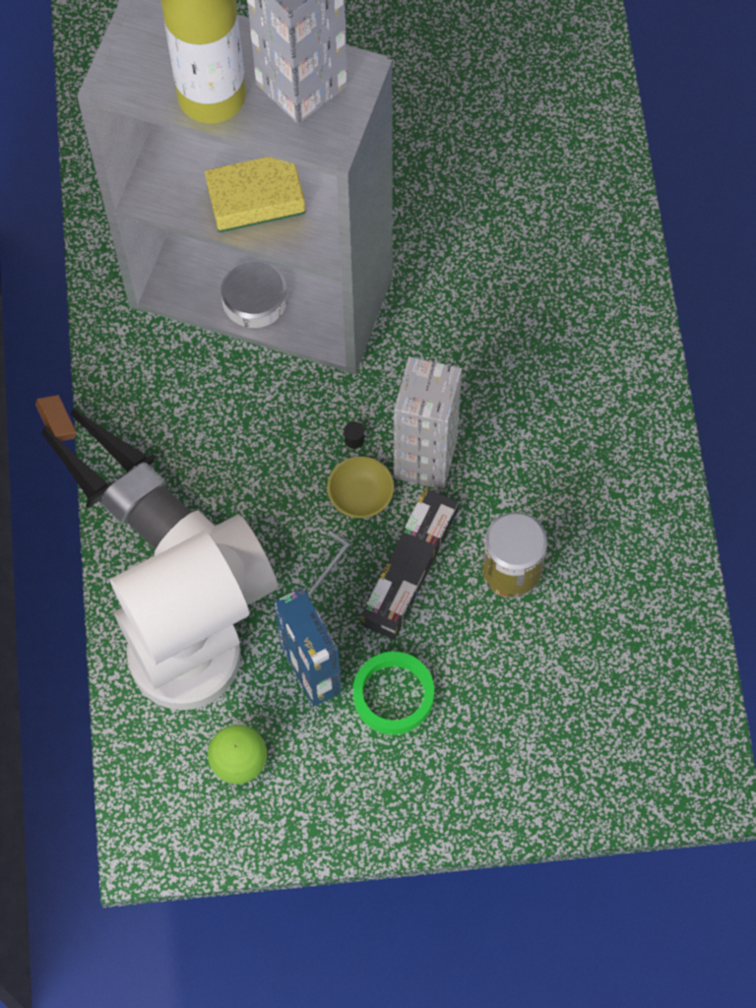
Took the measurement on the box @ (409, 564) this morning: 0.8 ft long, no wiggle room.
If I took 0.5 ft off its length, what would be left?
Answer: 0.3 ft
